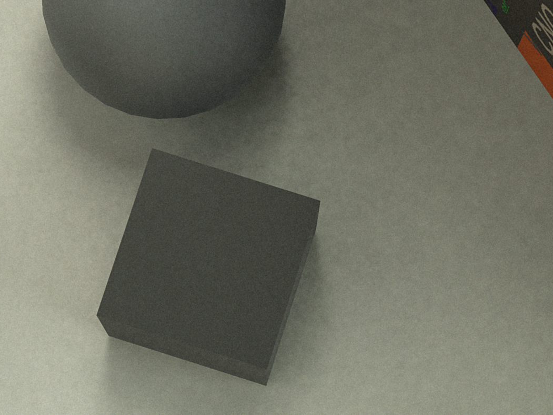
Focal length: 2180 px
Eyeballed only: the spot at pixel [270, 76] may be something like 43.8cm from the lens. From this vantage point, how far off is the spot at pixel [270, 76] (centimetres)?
Roughly 53.4cm.
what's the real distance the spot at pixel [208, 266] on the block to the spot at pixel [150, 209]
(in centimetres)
Roughly 1.8cm.
